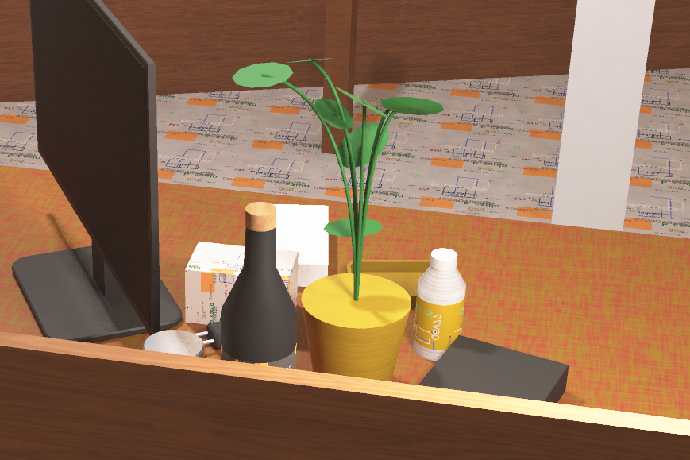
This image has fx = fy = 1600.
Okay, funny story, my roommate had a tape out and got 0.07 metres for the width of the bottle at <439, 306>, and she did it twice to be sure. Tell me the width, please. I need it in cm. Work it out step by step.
Physical size = 7.0 cm, as given
No estimate is needed, so the answer is 7.0 cm.
